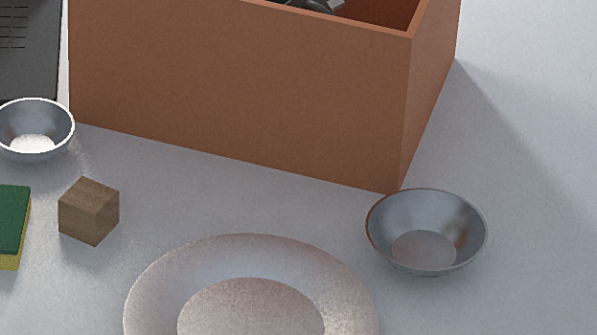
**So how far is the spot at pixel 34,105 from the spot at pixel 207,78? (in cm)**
21 cm.

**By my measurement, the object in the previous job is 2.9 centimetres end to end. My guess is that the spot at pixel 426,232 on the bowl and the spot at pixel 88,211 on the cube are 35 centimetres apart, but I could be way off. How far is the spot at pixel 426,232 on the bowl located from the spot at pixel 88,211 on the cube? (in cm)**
36 cm.

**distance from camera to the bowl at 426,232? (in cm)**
264 cm.

